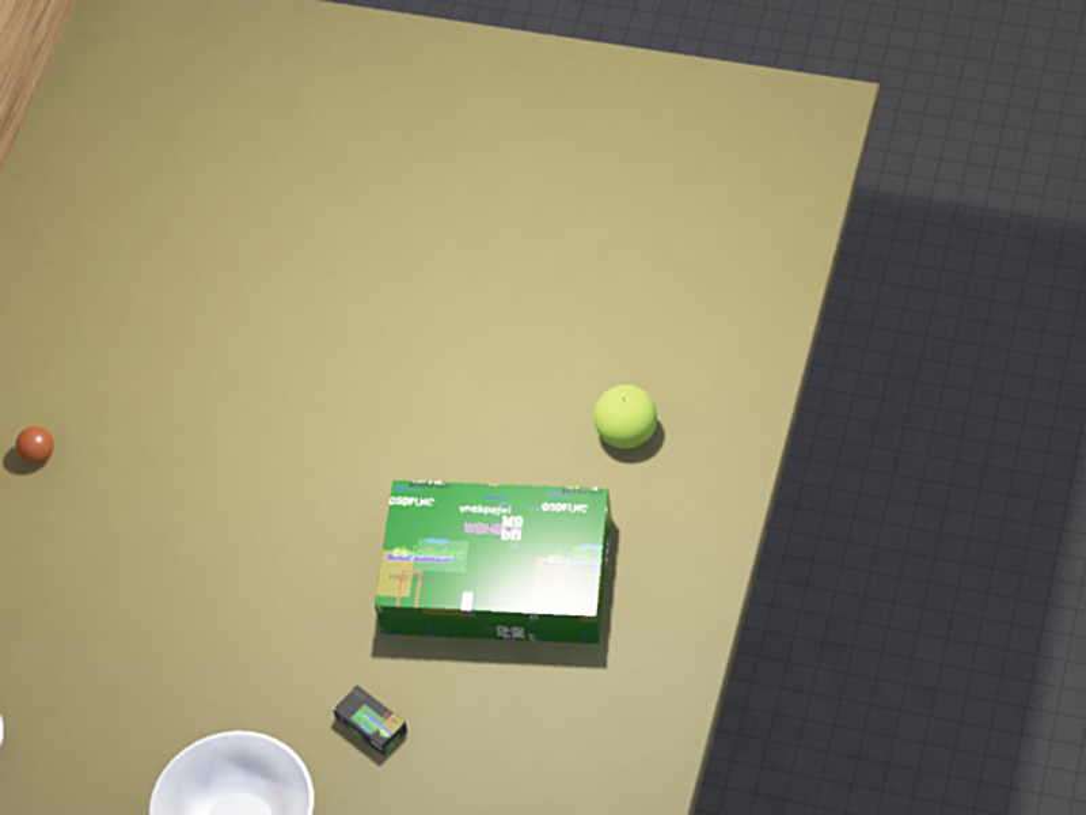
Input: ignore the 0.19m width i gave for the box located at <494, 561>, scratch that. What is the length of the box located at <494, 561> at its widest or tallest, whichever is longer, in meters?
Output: approx. 0.24m
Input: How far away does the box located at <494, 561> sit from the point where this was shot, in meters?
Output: approx. 3.15m
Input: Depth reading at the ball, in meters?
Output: approx. 3.31m
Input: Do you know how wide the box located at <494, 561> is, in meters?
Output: approx. 0.17m
